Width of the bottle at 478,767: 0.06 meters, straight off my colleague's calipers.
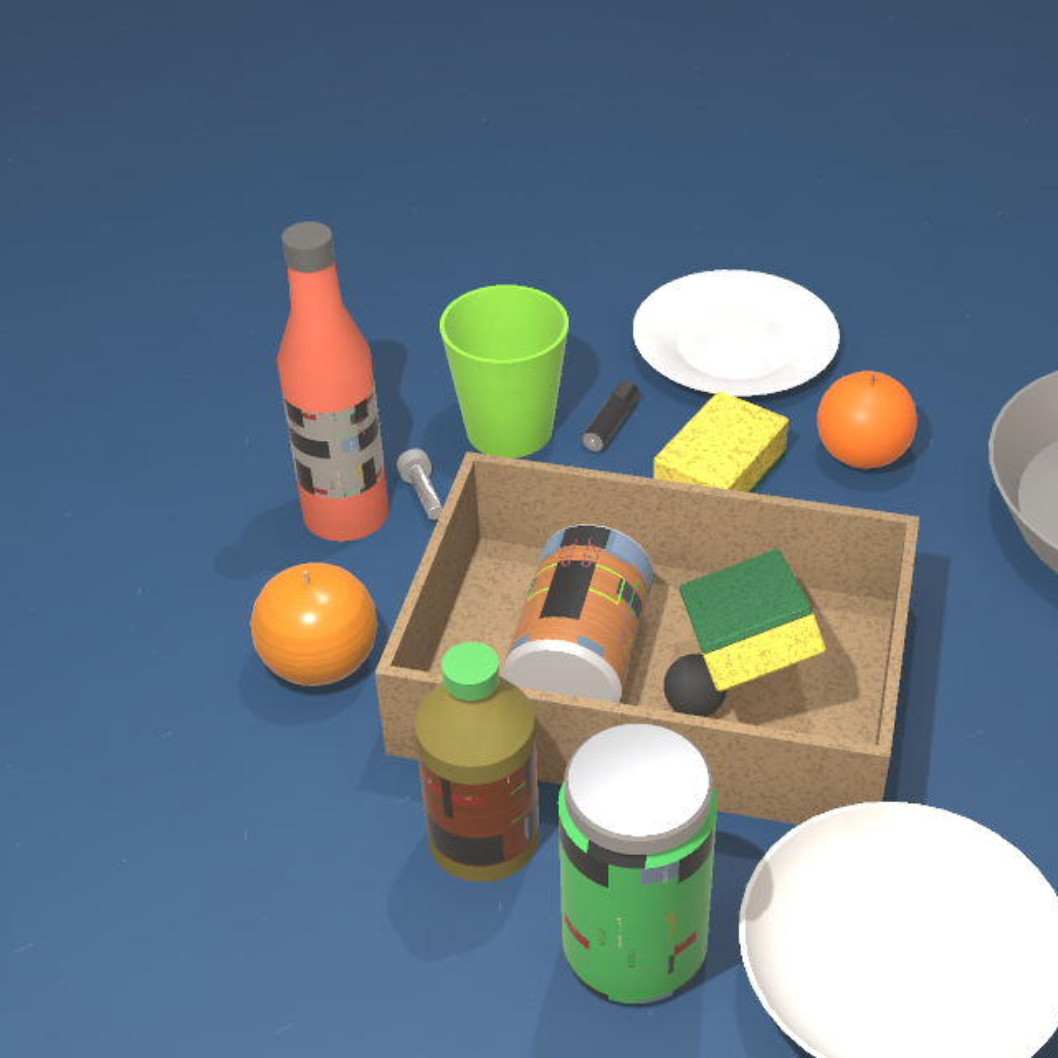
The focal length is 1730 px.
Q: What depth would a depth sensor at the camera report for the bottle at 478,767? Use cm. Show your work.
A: True size = 6.0 cm (your figure)
Edges: (420, 767), (534, 756)
Size in pixels = sqrt((534 - 420)^2 + (767 - 756)^2) = 115 px
Depth = focal length * true size / size in pixels = 1730 * 6.0 / 115 = 90.3 cm
